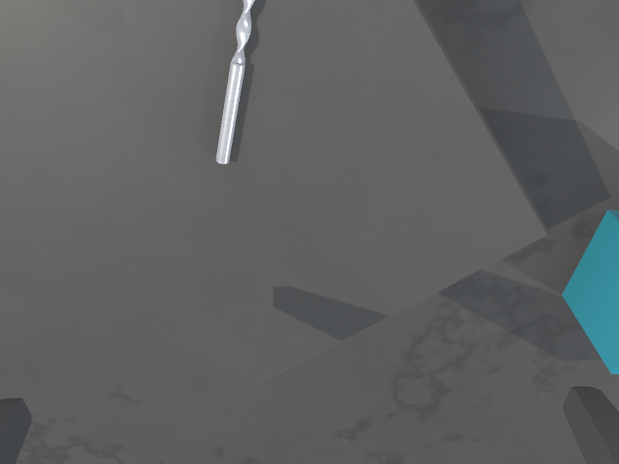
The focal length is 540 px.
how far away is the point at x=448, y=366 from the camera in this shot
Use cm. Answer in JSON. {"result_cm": 25}
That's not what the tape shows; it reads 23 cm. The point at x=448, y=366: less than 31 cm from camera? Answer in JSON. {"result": true}
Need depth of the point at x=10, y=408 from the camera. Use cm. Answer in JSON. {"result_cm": 9}
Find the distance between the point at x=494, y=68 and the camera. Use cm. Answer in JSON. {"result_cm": 16}
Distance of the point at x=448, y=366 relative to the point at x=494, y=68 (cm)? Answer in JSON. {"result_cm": 13}
